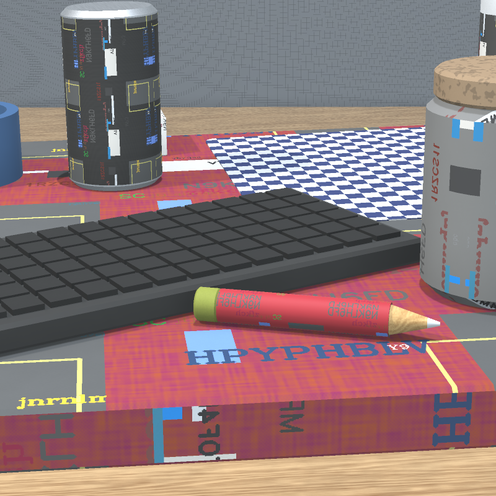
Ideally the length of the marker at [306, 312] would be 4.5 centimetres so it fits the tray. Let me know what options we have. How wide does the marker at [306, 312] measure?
1.6 centimetres or so.

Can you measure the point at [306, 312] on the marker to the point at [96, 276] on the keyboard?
I'd say 10.8 centimetres.

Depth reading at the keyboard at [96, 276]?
Looks like 58.8 centimetres.

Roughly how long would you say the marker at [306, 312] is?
Around 11.5 centimetres, longest side.

